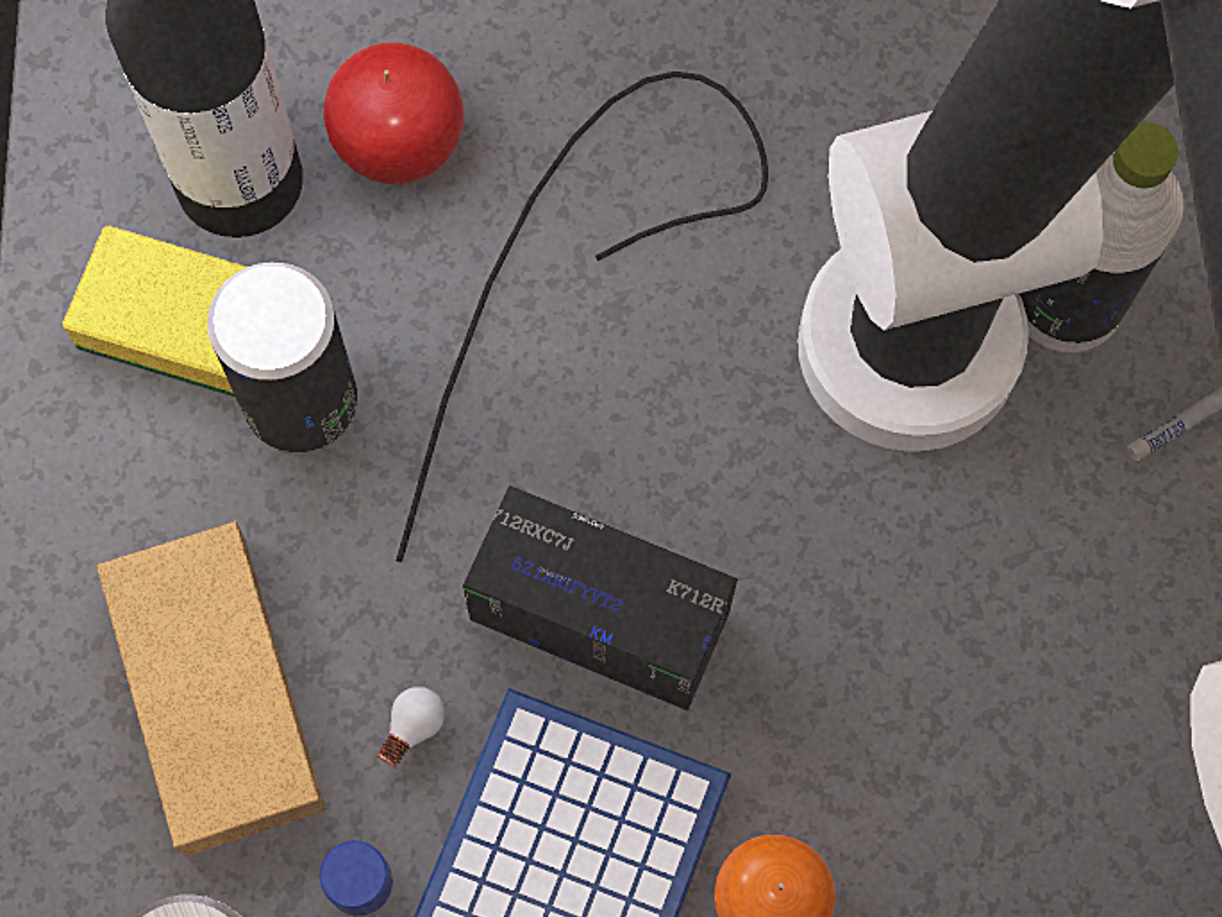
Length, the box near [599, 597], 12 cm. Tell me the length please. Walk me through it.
Real size = 12.0 cm (your figure)
There's nothing to calculate: the length is 12.0 cm.
